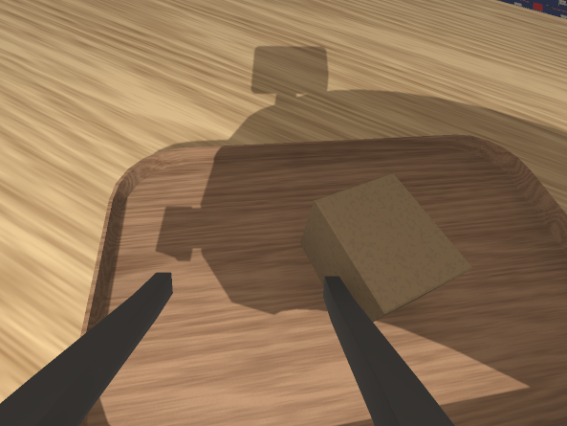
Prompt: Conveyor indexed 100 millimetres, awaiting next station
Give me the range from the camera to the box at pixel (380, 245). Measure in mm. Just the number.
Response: 135

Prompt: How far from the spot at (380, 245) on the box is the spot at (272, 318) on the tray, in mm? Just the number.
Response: 75

